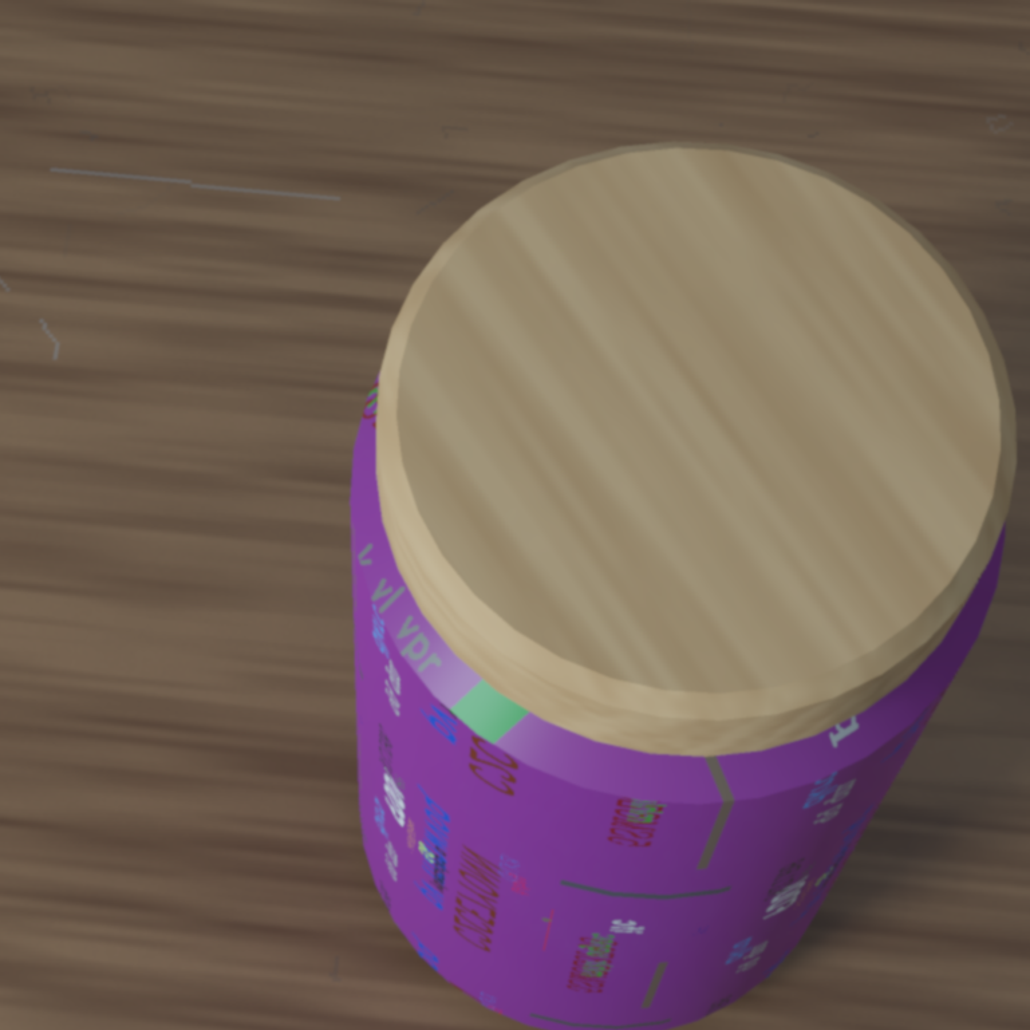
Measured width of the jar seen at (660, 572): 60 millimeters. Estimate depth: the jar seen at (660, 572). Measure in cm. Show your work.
Actual span: about 6.0 cm, as given
Opposite edges: (351, 483), (945, 692)
Apparent span = sqrt((945 - 351)^2 + (692 - 483)^2) = 630 px
Focal length: about 2660 px
Distance = focal length * actual span / apparent span = 2660 * 6.0 / 630 = 25.3 cm
